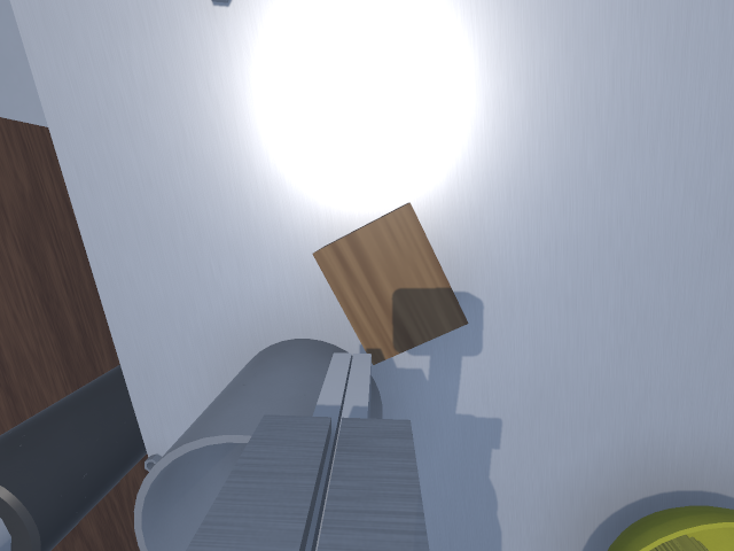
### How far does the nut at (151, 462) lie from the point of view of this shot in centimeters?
21.9

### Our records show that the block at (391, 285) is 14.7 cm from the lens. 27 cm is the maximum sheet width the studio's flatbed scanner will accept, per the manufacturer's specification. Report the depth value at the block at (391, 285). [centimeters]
14.7

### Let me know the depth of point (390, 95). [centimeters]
15.3

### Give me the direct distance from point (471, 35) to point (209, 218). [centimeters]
15

